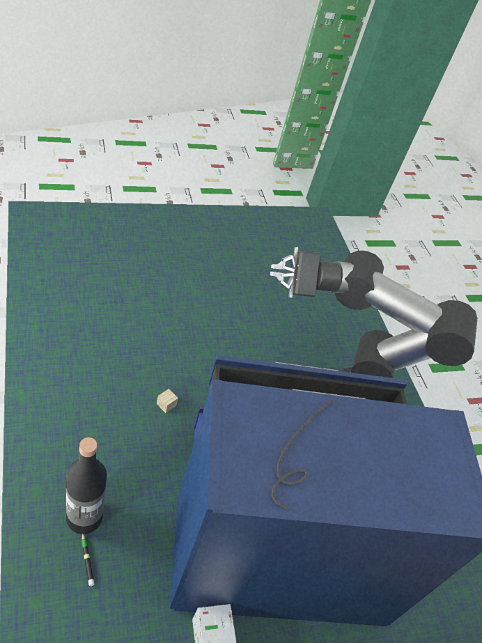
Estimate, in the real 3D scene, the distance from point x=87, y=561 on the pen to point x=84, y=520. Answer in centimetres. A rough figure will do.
9 cm.
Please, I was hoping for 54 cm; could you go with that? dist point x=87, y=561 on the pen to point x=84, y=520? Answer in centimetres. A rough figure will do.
9 cm.
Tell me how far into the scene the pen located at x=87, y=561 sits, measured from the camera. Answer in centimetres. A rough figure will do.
126 cm.
